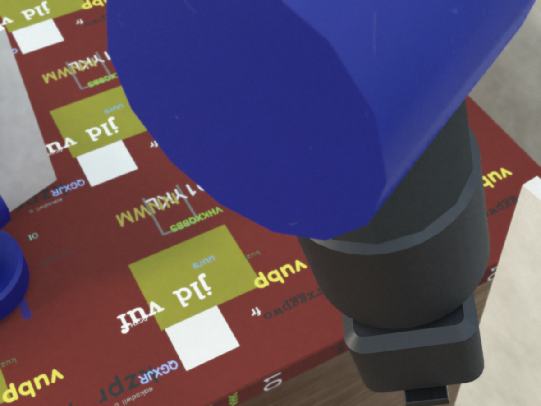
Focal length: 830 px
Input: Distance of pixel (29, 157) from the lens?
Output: The camera is 36 in from pixel (29, 157).
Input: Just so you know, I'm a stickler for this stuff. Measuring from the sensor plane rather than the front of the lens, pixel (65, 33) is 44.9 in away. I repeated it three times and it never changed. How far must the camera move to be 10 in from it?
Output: That comes to 34.9 in.
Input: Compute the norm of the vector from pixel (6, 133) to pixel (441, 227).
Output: It comes to 27.2 in.
